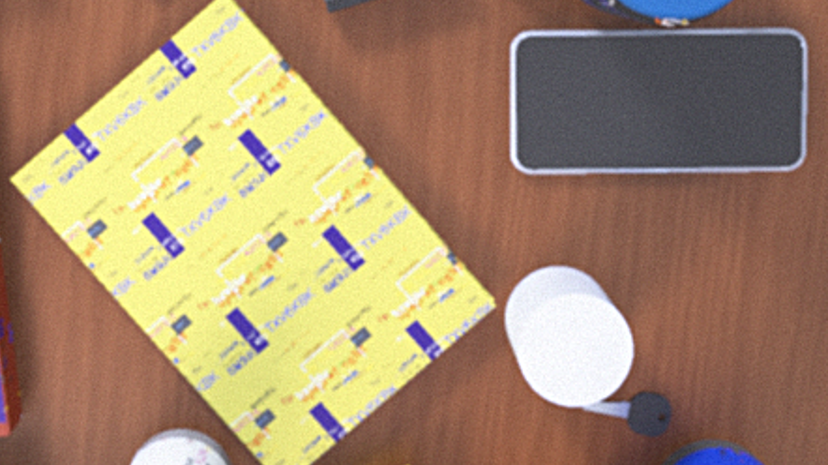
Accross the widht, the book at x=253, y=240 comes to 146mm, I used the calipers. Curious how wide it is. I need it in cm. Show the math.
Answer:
Physical size ≈ 14.6 cm (your figure)
There's nothing to calculate: the width is 14.6 cm.
